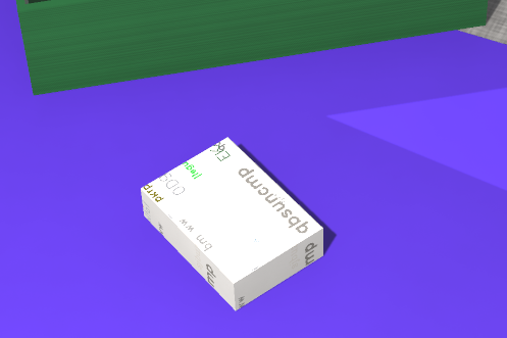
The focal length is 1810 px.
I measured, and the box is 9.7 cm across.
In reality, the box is 9.7 cm wide.
